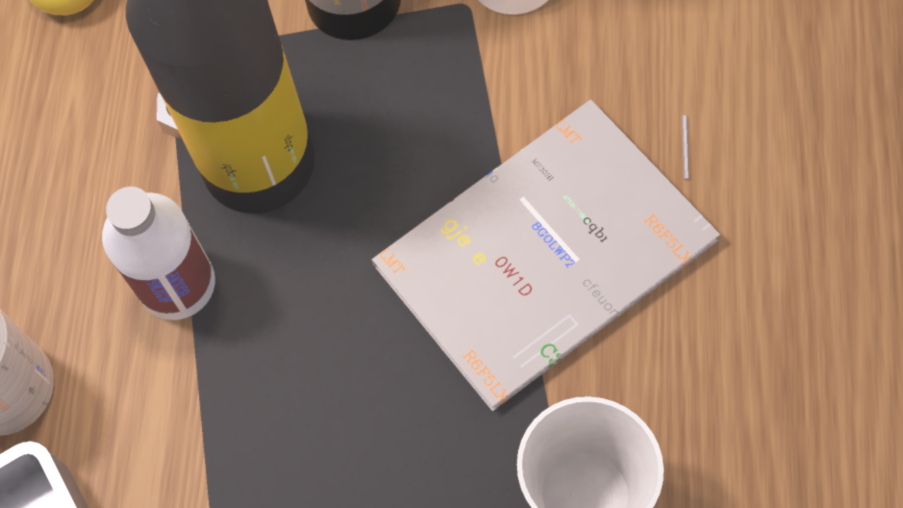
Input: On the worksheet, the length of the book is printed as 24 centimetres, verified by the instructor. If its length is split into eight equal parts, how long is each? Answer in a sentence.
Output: That comes to 3 centimetres.
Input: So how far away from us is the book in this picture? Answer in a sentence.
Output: The book has a depth from the camera of 122 centimetres.
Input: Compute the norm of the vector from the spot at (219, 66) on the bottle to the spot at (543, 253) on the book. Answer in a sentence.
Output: Going straight from the spot at (219, 66) on the bottle to the spot at (543, 253) on the book covers 34 centimetres.
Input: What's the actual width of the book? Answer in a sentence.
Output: The book has a width of 17 centimetres.
